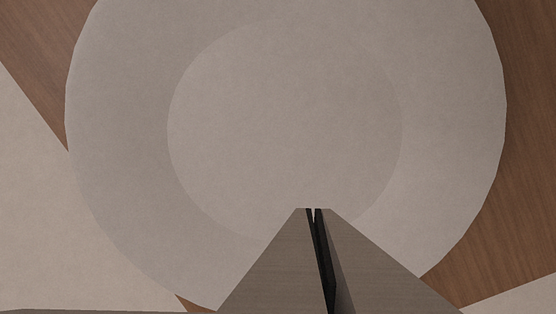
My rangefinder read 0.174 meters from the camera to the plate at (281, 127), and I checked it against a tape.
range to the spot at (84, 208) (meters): 0.194
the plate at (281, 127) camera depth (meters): 0.174
